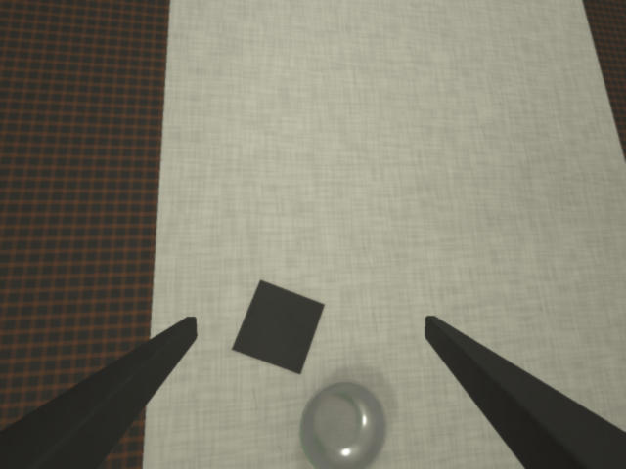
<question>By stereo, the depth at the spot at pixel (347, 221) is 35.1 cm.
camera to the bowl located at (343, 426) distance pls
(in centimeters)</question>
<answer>Approximately 30.3 cm</answer>
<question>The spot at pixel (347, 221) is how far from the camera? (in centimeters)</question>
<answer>35.1 cm</answer>
